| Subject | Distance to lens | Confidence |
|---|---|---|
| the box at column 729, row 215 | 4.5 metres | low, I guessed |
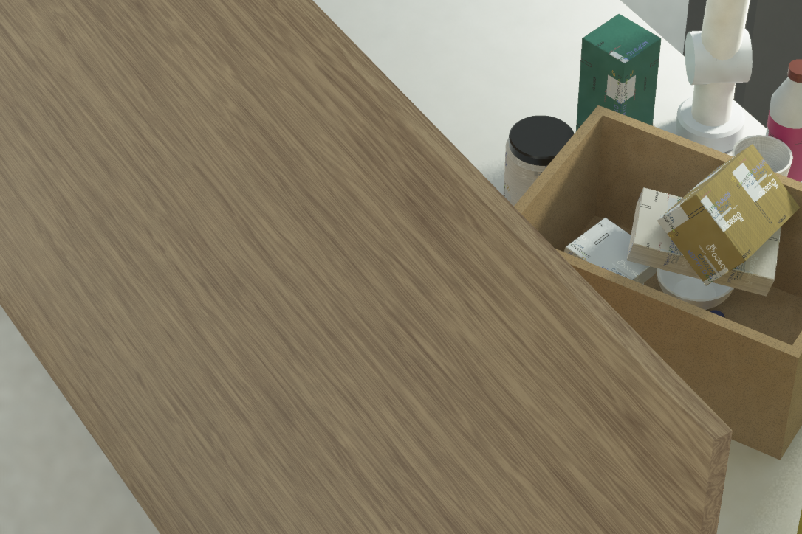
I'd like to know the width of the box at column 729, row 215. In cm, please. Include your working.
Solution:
Depth ~ 242.6 cm
Edge pixels: (703, 180), (755, 250)
Size in pixels = sqrt((755 - 703)**2 + (250 - 180)**2) = 87 px
Focal length ~ 2160 px
True size = depth * size in pixels / focal length = 242.6 * 87 / 2160 = 9.8 cm
